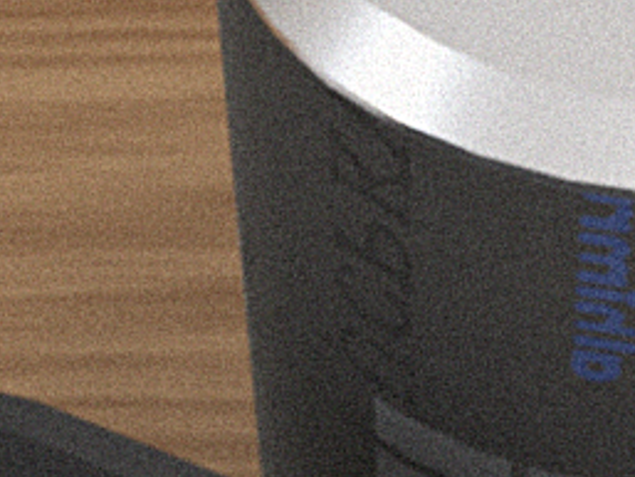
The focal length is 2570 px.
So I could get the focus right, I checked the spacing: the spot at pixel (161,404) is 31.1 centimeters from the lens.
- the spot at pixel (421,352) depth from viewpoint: 20.1 centimeters
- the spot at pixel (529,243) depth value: 18.5 centimeters
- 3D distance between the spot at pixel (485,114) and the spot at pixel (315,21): 1.6 centimeters
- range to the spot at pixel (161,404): 31.1 centimeters
